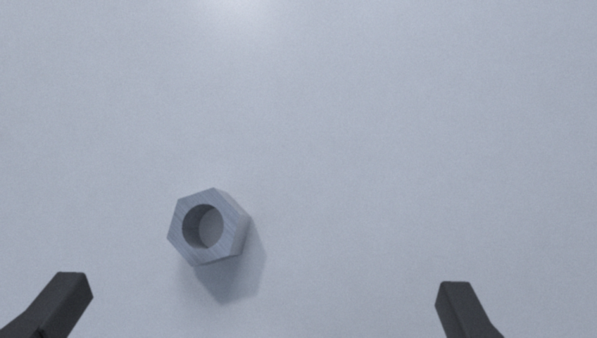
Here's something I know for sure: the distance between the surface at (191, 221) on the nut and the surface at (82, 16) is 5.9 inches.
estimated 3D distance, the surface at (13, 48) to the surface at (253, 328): 8.8 inches
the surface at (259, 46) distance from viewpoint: 7.5 inches
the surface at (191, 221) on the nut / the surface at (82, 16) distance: 5.9 inches
